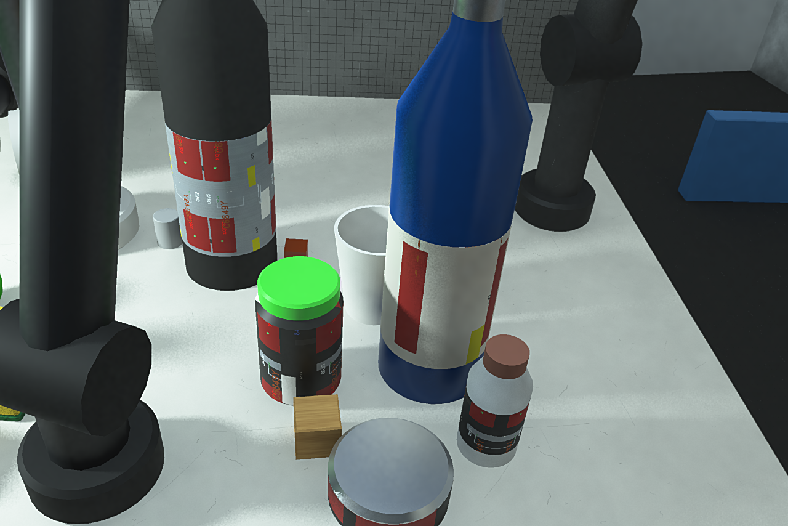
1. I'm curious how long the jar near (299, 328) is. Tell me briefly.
The longest visible dimension of the jar near (299, 328) is 10.6 cm.
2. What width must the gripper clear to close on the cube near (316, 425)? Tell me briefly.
Edge to edge, the cube near (316, 425) spans 3.3 cm.
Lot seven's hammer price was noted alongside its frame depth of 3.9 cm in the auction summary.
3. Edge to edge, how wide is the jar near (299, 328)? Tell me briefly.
In reality, the jar near (299, 328) is 6.2 cm wide.
